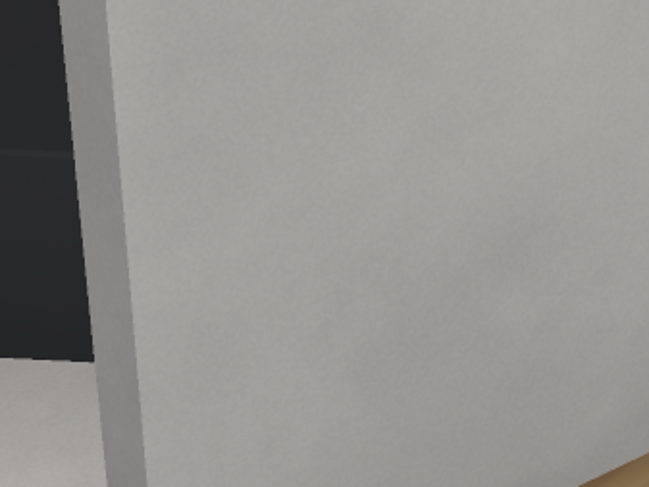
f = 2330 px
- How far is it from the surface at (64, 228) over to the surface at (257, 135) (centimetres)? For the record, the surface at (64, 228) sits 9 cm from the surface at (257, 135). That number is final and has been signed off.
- 9 cm
